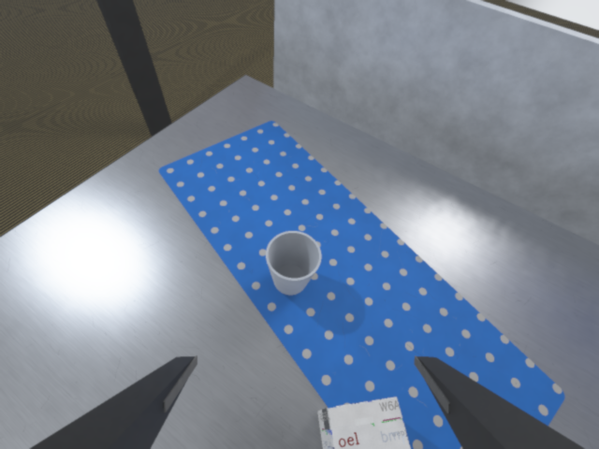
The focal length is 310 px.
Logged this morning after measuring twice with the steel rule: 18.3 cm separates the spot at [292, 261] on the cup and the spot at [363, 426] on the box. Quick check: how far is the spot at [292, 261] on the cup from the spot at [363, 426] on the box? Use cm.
18.3 cm
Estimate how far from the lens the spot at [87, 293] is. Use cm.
34.2 cm
